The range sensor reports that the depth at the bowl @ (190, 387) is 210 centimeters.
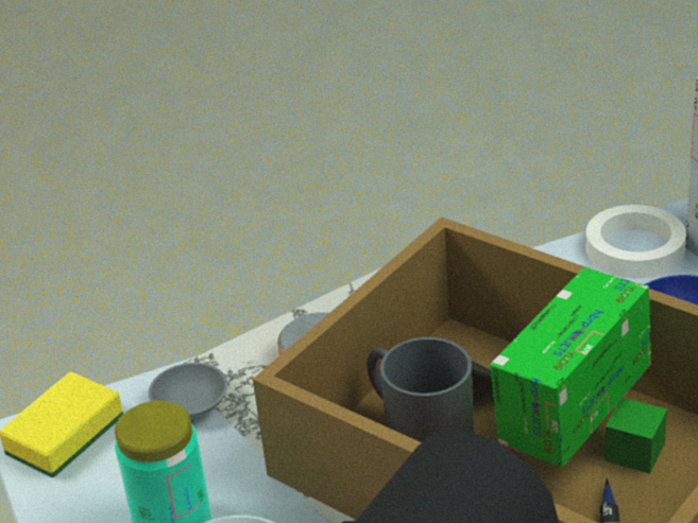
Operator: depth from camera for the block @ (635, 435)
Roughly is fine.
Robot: 187 centimeters from the camera.
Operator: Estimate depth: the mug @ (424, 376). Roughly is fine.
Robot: The depth is 198 centimeters.
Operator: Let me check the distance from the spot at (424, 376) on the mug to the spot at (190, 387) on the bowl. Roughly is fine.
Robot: It comes to 35 centimeters.
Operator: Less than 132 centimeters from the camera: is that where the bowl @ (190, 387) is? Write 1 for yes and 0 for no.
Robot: 0
